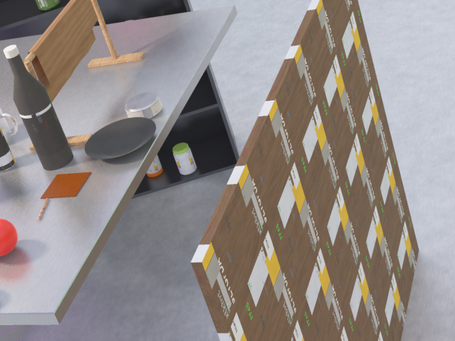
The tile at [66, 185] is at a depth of 228 cm.
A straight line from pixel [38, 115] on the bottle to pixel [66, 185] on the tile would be 17 cm long.
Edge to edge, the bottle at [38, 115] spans 8 cm.
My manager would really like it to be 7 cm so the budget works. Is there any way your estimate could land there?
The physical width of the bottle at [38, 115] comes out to 8 cm.
